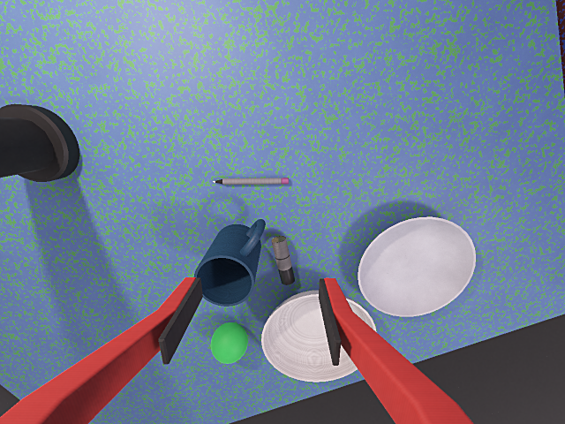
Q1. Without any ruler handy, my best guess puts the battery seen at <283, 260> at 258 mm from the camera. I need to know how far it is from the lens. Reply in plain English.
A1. Along the camera's viewing axis, the battery seen at <283, 260> is 333 mm out.

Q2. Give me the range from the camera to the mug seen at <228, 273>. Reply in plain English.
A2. The distance between the lens and the mug seen at <228, 273> is 332 mm.

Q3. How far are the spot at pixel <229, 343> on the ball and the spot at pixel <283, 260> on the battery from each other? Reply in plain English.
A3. Going straight from the spot at pixel <229, 343> on the ball to the spot at pixel <283, 260> on the battery covers 148 mm.

